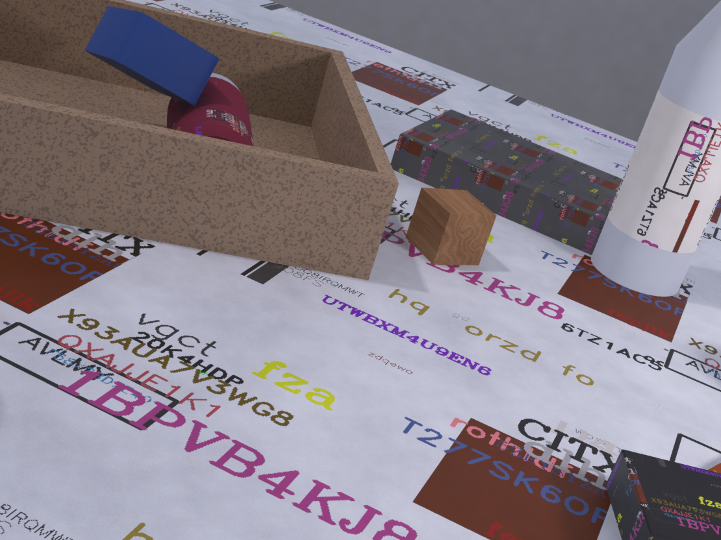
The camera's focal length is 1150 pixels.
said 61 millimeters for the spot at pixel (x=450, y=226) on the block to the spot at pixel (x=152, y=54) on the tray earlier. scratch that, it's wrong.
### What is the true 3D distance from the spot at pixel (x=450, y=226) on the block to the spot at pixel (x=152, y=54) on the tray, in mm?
246

